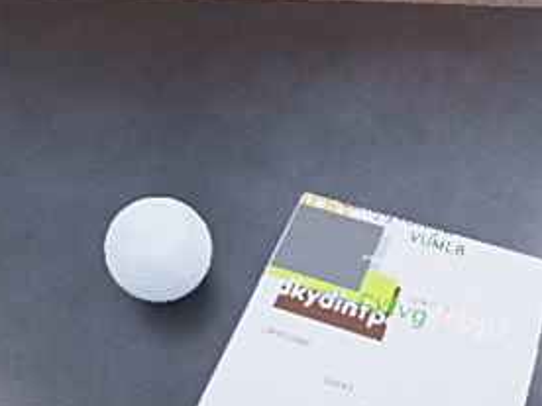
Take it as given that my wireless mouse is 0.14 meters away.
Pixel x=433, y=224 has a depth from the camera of 0.43 meters.
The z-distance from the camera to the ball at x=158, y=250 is 0.37 meters.
